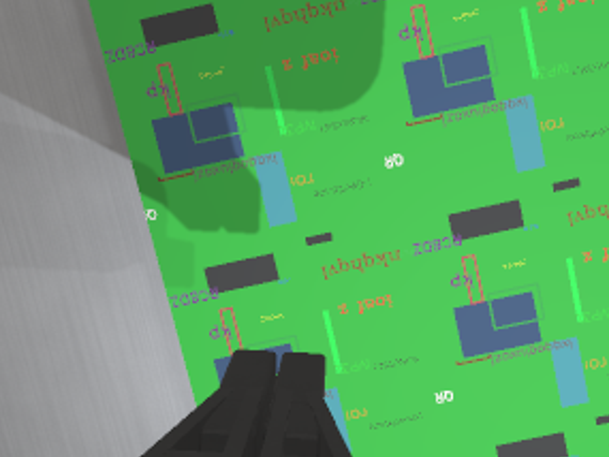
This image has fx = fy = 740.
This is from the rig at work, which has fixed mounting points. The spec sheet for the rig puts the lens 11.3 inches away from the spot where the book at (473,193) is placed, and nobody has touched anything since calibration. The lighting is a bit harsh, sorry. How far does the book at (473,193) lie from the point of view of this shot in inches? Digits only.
11.3
